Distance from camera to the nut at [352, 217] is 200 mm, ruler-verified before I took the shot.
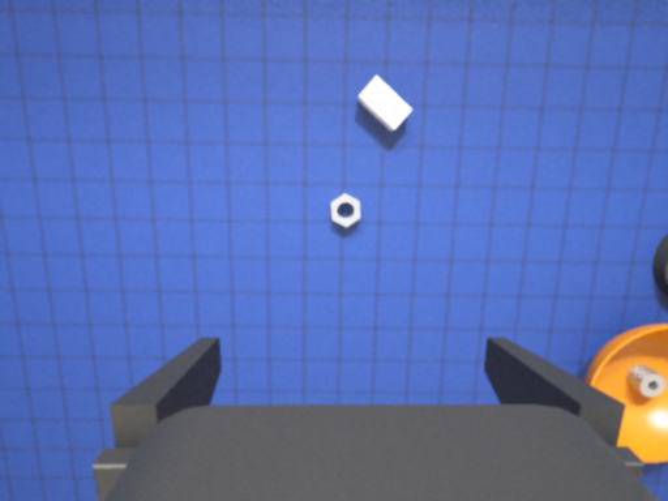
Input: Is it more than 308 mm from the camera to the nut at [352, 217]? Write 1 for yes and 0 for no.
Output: 0
